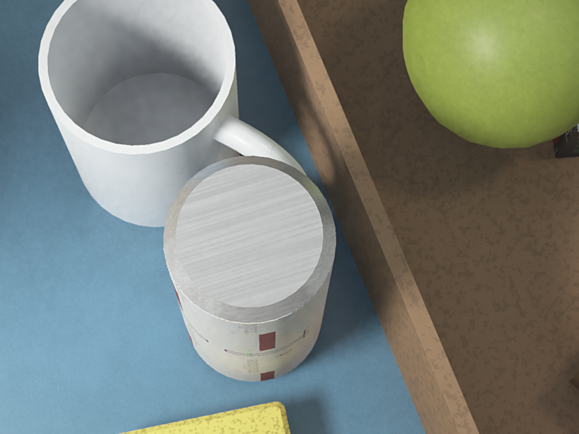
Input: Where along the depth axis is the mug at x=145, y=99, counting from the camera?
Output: ~594 millimetres
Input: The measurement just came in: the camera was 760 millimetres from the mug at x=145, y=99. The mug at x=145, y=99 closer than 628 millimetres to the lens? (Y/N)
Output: N
